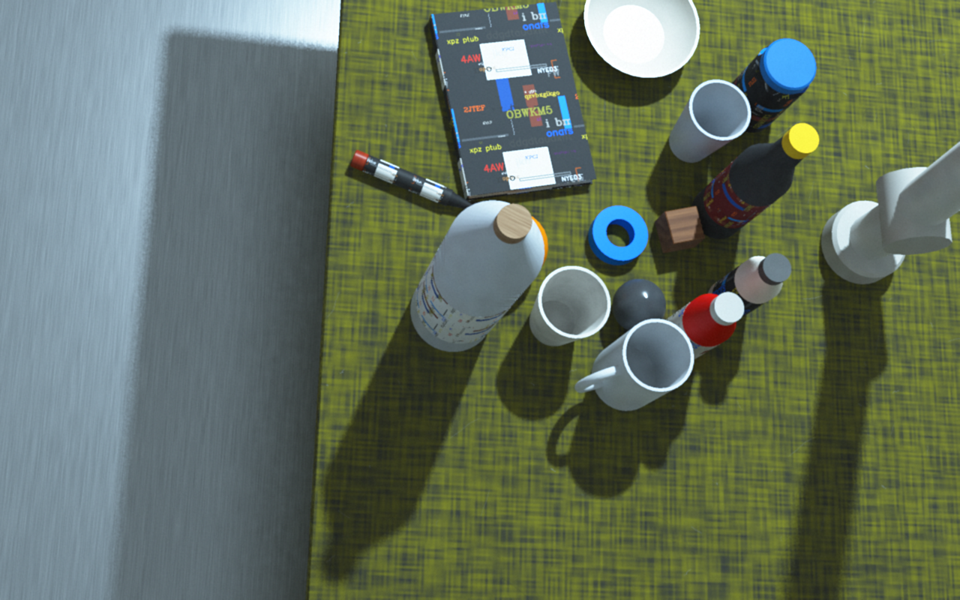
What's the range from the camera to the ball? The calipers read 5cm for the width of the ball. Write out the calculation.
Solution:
Real size = 5.0 cm (as stated)
Edge pixels: (613, 310), (662, 294)
Size in the image = sqrt((662 - 613)^2 + (310 - 294)^2) = 52 px
Focal length ≈ 1320 px
Distance from the camera = focal length * real size / size in the image = 1320 * 5.0 / 52 = 126.9 cm
